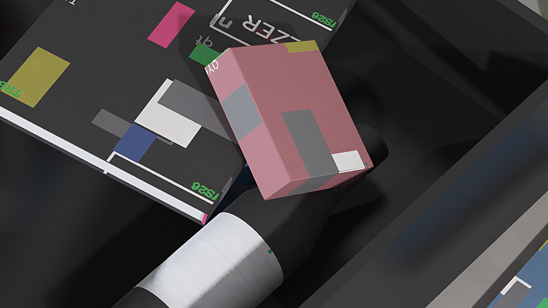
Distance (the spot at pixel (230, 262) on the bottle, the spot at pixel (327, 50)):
0.228 m.
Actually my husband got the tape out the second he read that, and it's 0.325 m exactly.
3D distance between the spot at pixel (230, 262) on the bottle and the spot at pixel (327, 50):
0.325 m.
